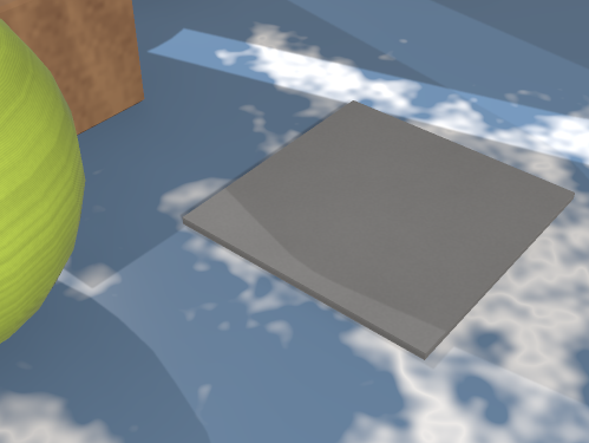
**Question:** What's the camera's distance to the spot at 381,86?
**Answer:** 26.4 cm

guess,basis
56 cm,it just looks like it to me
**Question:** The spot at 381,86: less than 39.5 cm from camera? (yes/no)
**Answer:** yes

